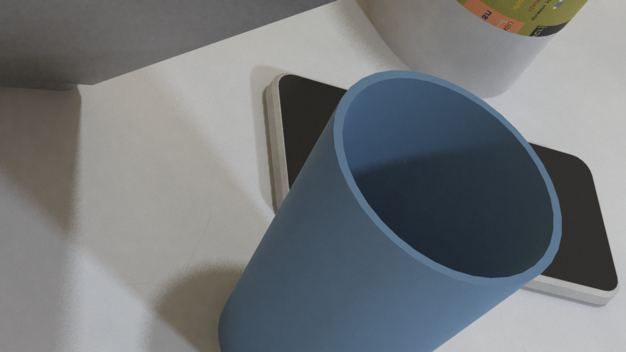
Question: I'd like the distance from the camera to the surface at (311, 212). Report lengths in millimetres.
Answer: Roughly 491mm.

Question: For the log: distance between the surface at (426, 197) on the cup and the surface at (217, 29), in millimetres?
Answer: Roughly 97mm.

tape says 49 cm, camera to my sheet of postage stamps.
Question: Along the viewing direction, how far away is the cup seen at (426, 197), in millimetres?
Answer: Roughly 546mm.

